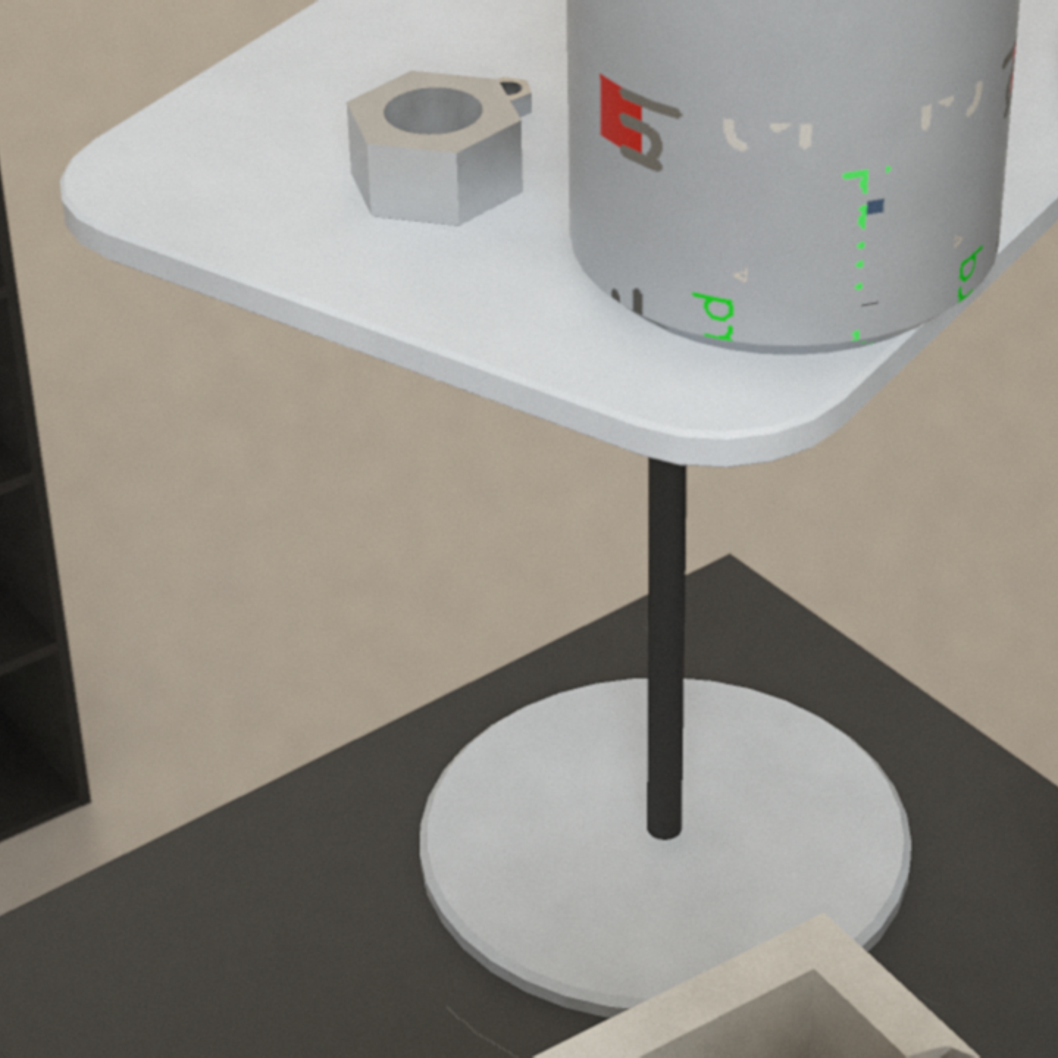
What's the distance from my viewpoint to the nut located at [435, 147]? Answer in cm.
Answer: 58.8 cm
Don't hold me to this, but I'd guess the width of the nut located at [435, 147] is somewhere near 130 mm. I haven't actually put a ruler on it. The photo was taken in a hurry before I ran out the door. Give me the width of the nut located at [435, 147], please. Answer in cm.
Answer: 3.4 cm
